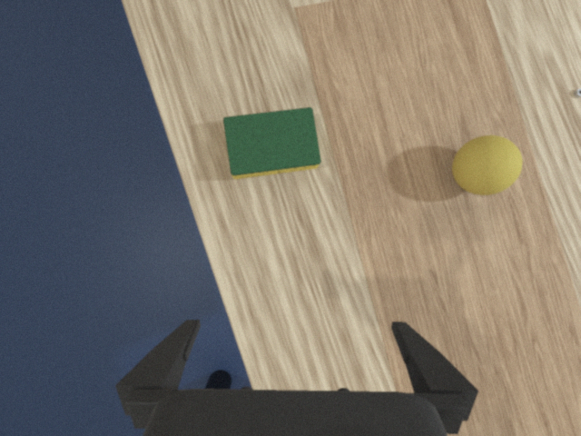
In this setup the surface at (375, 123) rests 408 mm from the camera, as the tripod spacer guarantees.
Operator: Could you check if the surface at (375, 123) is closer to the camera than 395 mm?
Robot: no
